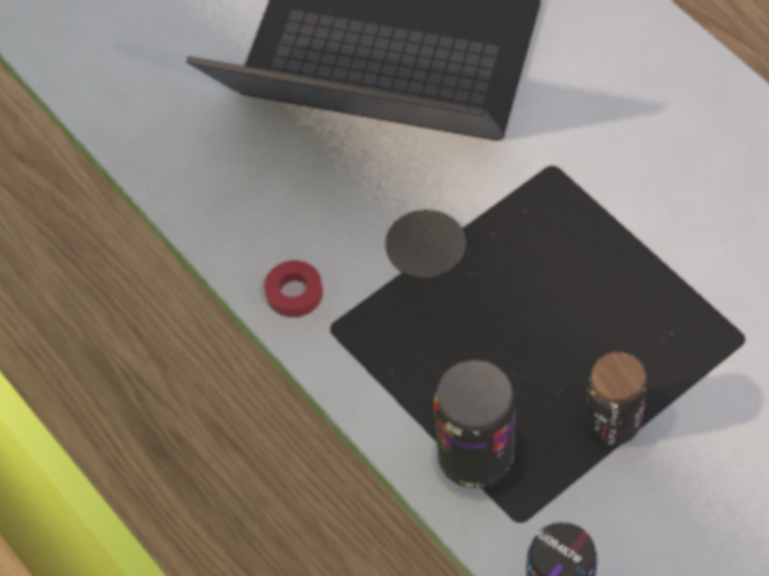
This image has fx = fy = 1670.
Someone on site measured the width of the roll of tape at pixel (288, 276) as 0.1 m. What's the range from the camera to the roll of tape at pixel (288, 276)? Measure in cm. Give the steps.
Actual size = 10.0 cm, as given
Endpoints: (264, 288), (322, 288)
Size in the image = 322 − 264 = 58 px
Distance = focal length × actual size ÷ size in the image = 1670 × 10.0 ÷ 58 = 287.9 cm
